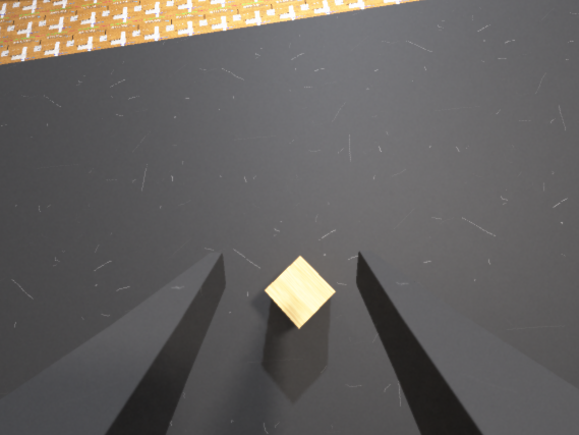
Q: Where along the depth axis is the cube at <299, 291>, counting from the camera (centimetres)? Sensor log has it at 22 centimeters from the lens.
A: 22 centimeters
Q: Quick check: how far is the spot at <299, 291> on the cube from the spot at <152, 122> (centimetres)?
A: 28.6 centimeters
